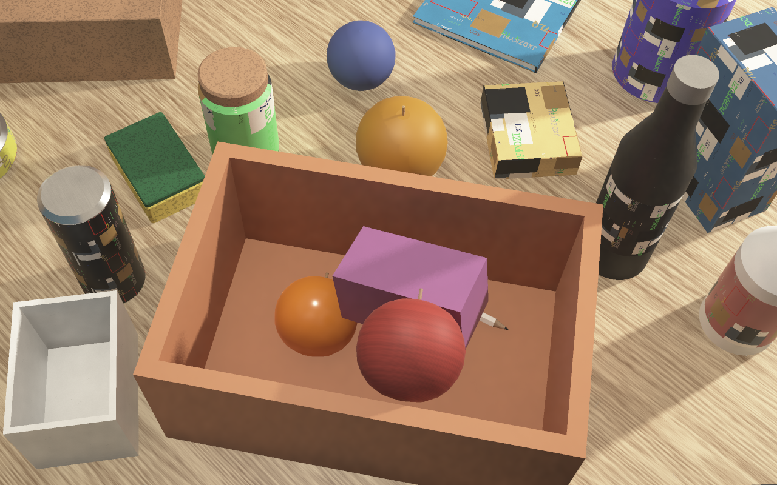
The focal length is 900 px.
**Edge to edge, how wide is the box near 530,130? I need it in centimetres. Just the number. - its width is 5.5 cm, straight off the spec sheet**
5.5

